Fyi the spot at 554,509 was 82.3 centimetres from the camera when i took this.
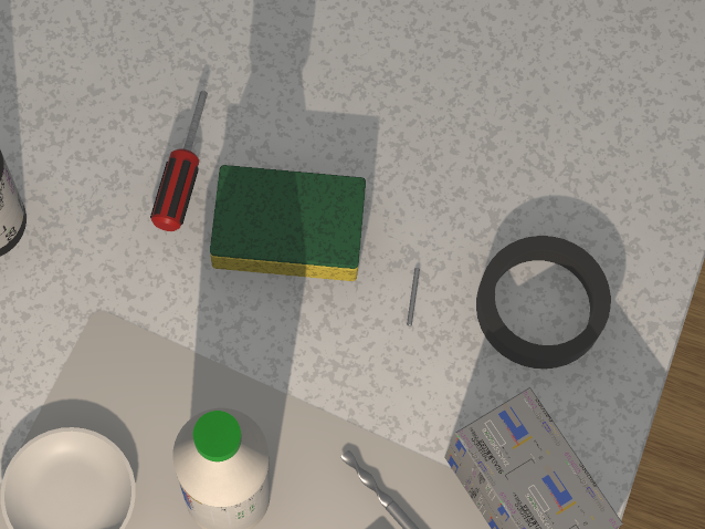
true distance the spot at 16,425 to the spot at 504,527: 28.1 centimetres
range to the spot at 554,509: 82.3 centimetres
